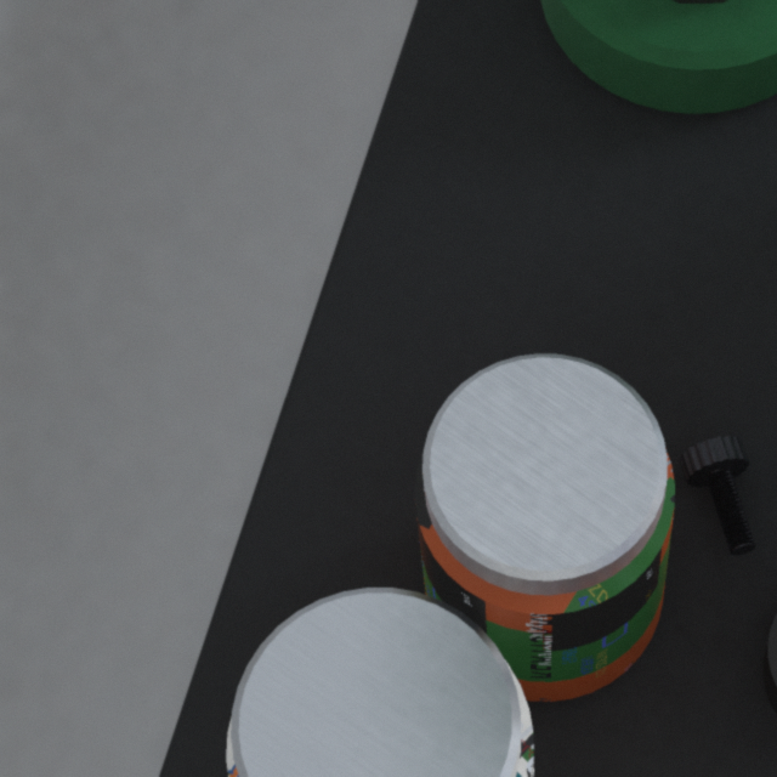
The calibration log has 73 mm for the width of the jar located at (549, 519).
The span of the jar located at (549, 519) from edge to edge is 73 mm.
